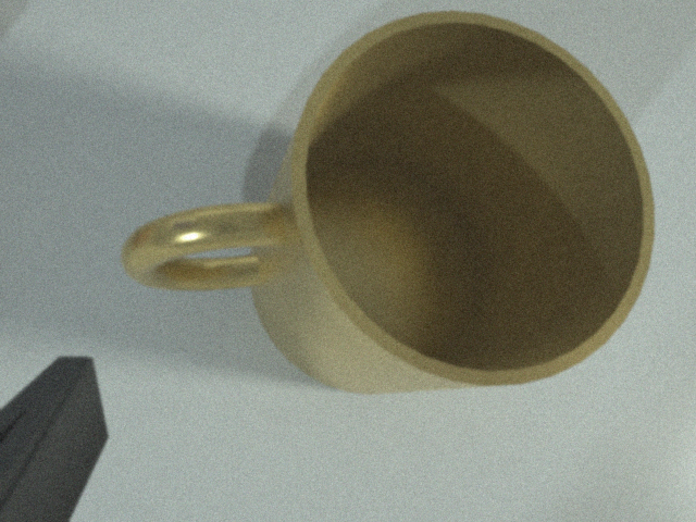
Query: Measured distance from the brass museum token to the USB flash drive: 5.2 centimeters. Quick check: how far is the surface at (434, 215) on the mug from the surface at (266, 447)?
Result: 9.9 centimeters
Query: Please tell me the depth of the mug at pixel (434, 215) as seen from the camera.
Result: 23.9 centimeters
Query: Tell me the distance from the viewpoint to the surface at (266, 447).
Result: 21.2 centimeters
